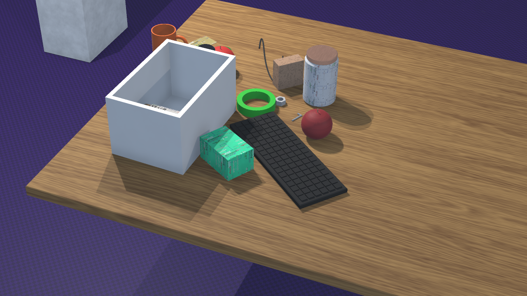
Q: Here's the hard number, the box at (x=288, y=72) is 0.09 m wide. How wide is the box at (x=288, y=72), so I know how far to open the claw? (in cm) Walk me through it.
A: Physical size ~ 9.0 cm (given)
No estimate is needed, so the answer is 9.0 cm.
